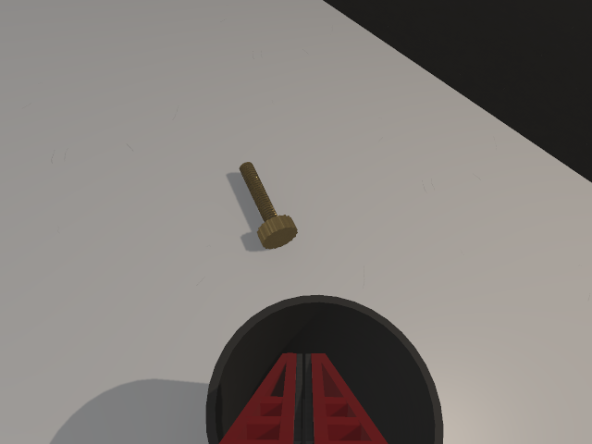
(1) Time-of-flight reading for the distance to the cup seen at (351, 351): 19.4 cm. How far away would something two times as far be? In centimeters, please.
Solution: 38.8 cm
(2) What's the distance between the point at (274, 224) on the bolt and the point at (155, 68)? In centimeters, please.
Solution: 18.4 cm
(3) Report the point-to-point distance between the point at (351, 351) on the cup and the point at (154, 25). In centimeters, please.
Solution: 33.9 cm
